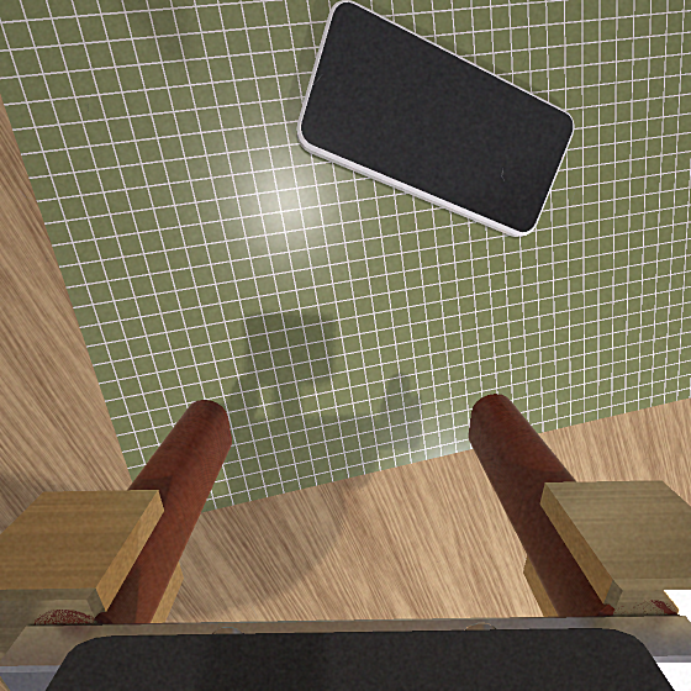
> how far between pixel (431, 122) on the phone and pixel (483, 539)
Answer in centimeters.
roughly 27.4 centimetres
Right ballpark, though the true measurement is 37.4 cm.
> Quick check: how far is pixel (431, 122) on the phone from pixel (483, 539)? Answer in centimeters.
I get 37.4 centimetres.
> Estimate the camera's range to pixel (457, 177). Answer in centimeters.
The camera is 26.8 centimetres from pixel (457, 177).
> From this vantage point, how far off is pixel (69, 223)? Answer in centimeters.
24.6 centimetres.
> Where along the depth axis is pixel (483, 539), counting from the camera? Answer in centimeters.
The camera is 35.7 centimetres from pixel (483, 539).
